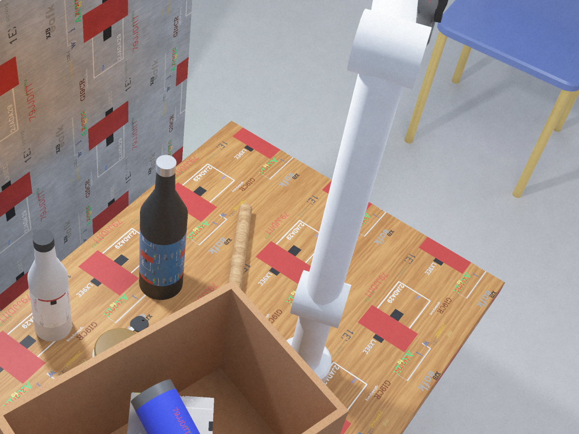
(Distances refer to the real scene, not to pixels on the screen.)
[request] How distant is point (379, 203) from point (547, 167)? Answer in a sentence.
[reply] The Euclidean distance from point (547, 167) to point (379, 203) measures 0.61 meters.
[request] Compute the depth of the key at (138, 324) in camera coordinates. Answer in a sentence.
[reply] Relative to the camera, the key at (138, 324) sits at a depth of 1.48 meters.
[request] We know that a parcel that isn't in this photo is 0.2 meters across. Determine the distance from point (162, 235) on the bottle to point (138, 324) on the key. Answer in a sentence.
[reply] In the real scene, point (162, 235) on the bottle and point (138, 324) on the key are separated by 0.18 meters, point to point.
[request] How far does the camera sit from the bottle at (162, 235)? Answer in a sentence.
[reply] The distance from the camera to the bottle at (162, 235) is 1.4 meters.
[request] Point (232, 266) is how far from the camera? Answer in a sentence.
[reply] The depth of point (232, 266) is 1.57 meters.
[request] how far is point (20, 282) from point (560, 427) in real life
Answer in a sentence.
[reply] The straight-line distance between point (560, 427) and point (20, 282) is 1.36 meters.
